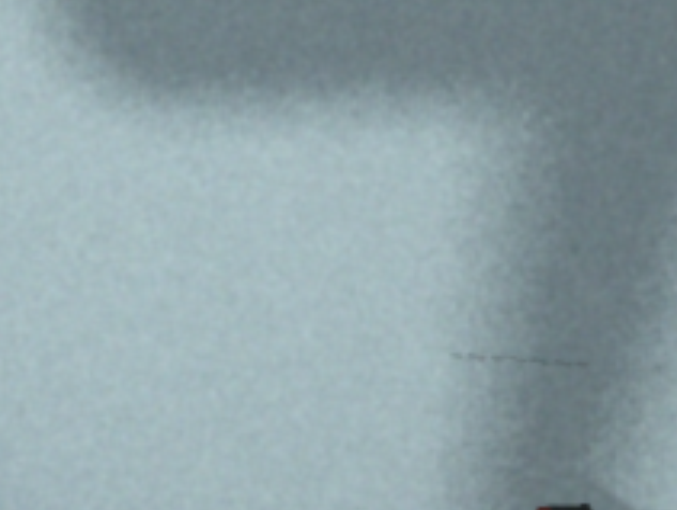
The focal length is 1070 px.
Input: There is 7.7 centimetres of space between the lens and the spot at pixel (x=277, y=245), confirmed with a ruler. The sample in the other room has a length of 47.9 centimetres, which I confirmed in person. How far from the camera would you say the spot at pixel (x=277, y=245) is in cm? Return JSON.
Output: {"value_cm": 7.7}
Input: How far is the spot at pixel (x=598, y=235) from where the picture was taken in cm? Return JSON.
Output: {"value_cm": 8}
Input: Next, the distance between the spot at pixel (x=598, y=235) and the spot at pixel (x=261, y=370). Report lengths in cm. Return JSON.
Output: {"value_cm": 3}
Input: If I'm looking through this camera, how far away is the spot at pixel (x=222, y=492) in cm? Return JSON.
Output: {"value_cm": 11.5}
